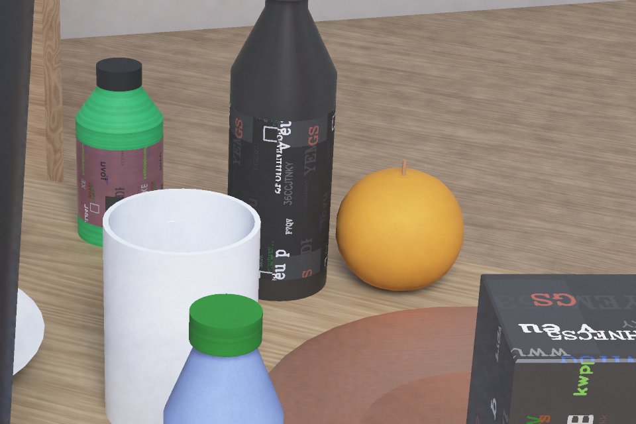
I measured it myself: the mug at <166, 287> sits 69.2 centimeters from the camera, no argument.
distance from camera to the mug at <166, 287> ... 69.2 centimeters.
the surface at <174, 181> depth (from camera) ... 275.5 centimeters.
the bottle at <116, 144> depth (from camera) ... 88.8 centimeters.
